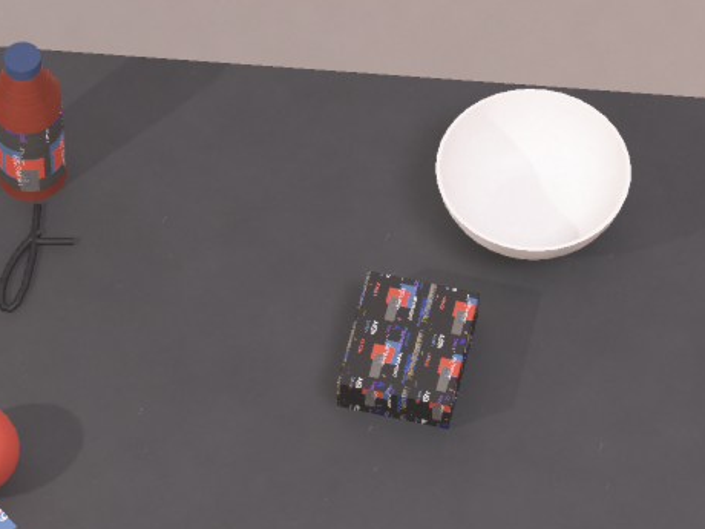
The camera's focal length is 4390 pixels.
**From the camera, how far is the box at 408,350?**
Roughly 3.56 m.

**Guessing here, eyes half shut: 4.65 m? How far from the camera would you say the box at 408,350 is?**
Roughly 3.56 m.

